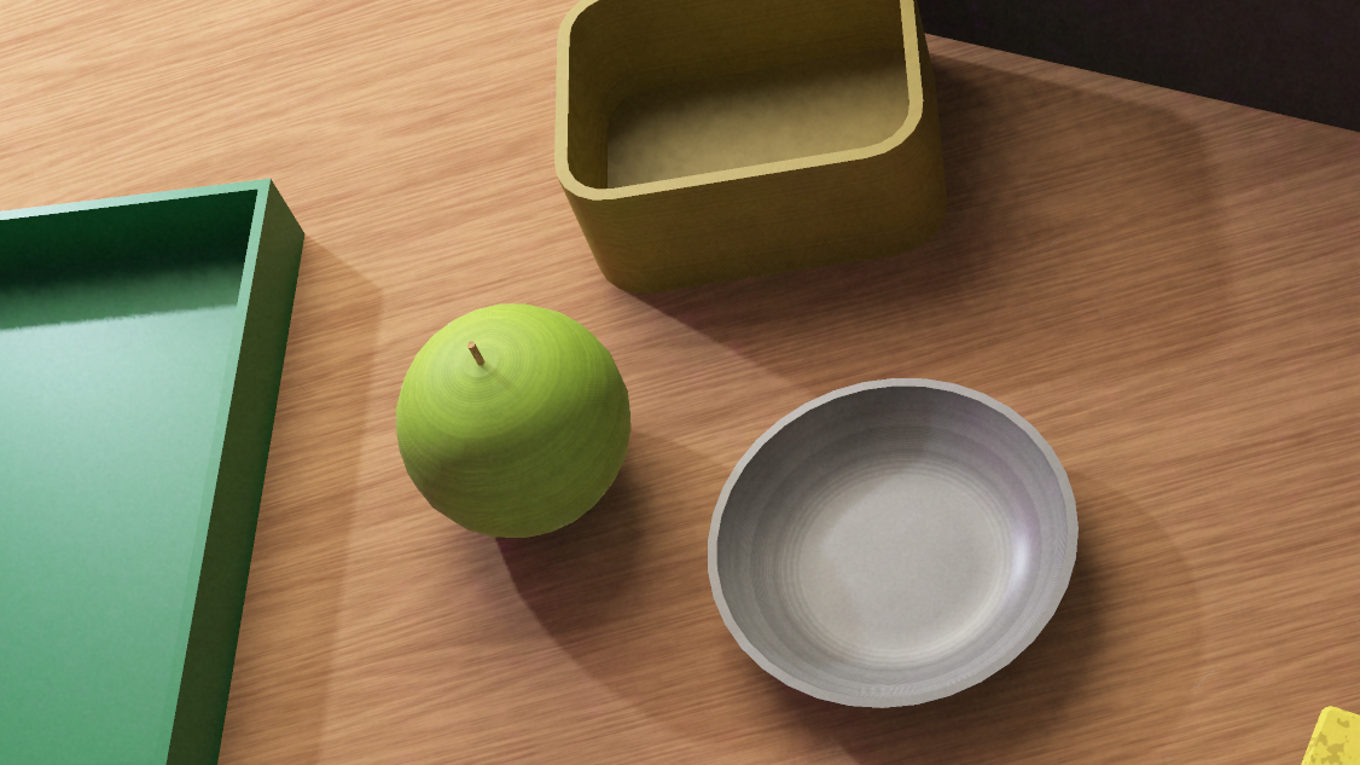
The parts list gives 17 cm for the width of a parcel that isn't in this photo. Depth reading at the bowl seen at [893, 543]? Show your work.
True span ≈ 11.3 cm
Endpoints: (708, 543), (1076, 543)
Apparent span = 1076 − 708 = 368 px
Focal length ≈ 2320 px
Distance = focal length × true span ÷ apparent span = 2320 × 11.3 ÷ 368 = 71.2 cm
